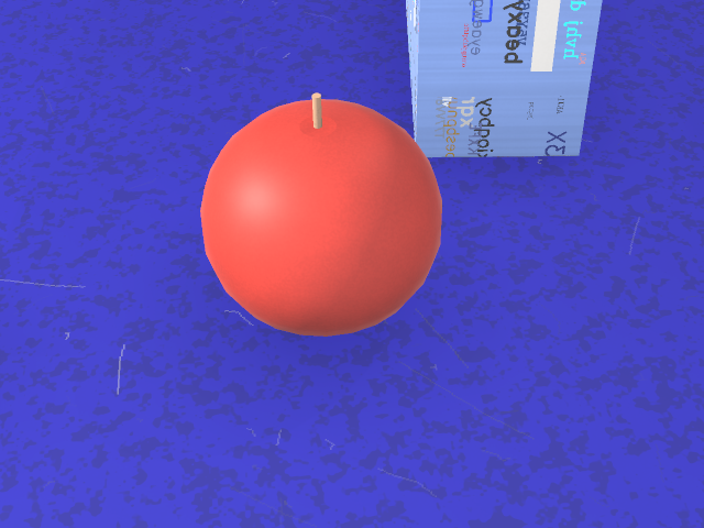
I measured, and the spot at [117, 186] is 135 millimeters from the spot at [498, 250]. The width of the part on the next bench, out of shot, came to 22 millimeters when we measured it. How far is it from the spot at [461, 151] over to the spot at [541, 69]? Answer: Straight line: 42 millimeters.
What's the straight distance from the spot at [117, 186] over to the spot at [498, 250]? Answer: 135 millimeters
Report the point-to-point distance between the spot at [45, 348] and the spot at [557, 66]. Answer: 188 millimeters
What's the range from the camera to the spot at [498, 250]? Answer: It's 354 millimeters away.
